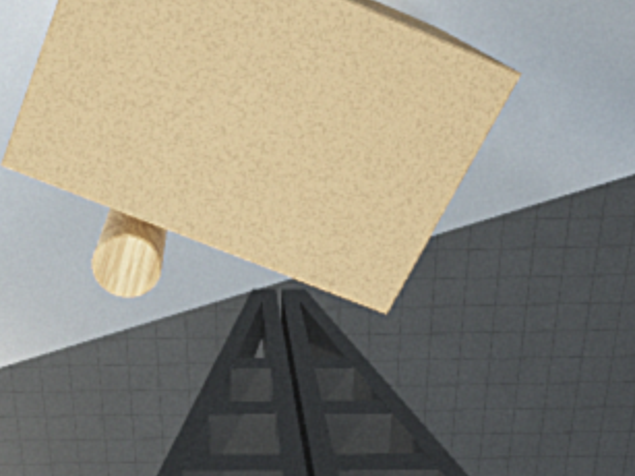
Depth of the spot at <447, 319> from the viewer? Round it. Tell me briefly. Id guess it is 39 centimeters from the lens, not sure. Estimated at 36 centimeters.
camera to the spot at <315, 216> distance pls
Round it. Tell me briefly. It's roughly 23 centimeters from the lens.
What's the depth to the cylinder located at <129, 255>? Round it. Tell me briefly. 26 centimeters, roughly.
